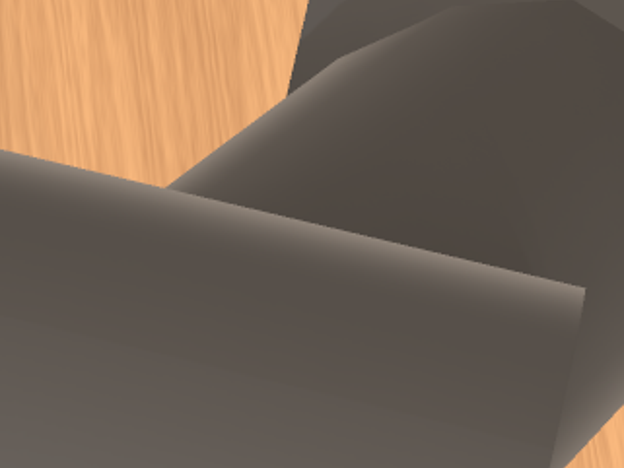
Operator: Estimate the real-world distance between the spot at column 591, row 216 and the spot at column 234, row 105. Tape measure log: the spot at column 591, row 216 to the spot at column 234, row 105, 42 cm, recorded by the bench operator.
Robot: 42 cm
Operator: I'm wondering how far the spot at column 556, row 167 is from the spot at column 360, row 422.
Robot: 8.2 cm
